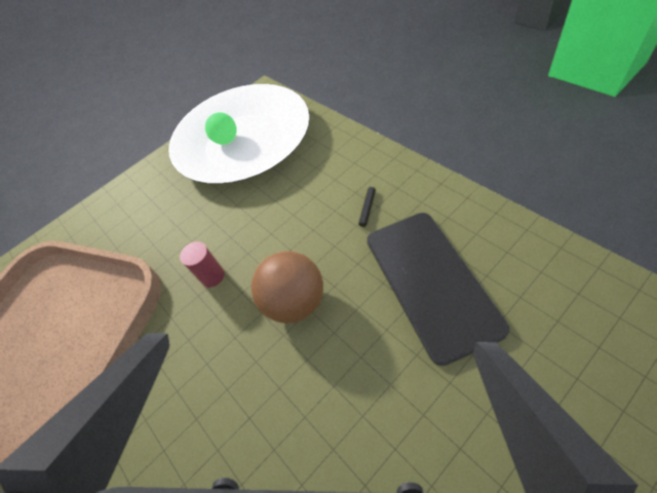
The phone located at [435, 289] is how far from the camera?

roughly 36 cm

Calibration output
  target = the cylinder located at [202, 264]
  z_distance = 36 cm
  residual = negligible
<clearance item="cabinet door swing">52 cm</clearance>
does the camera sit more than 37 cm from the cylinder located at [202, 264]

no

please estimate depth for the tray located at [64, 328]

roughly 39 cm

